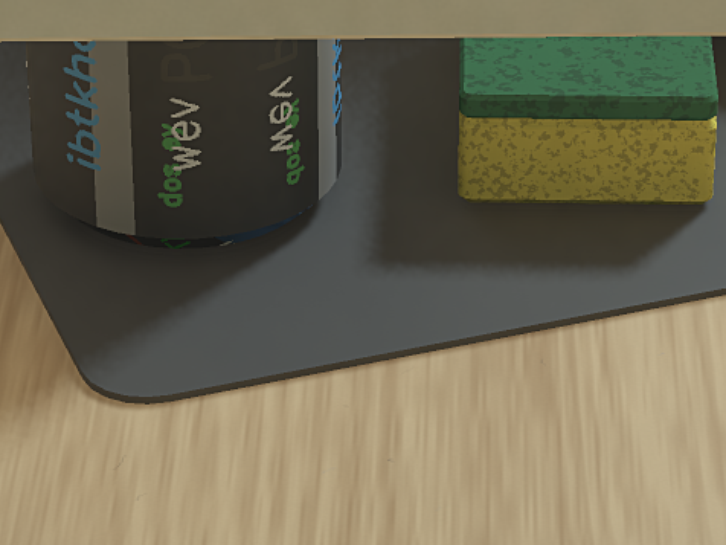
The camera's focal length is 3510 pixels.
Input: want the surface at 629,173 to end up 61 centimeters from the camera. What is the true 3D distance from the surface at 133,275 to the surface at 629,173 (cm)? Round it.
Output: Approximately 11 centimeters
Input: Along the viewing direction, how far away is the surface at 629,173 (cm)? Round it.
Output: Approximately 79 centimeters
